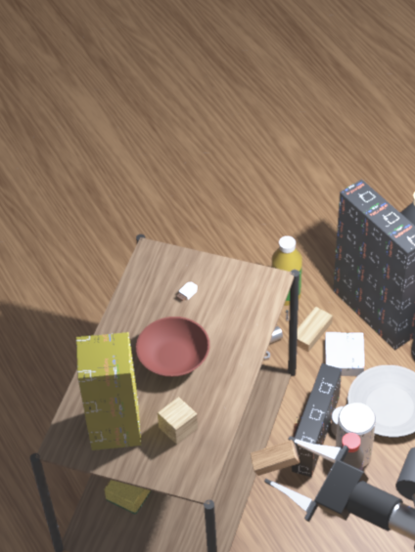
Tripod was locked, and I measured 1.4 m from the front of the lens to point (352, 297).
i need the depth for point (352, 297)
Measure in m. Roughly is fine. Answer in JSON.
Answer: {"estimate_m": 1.4}
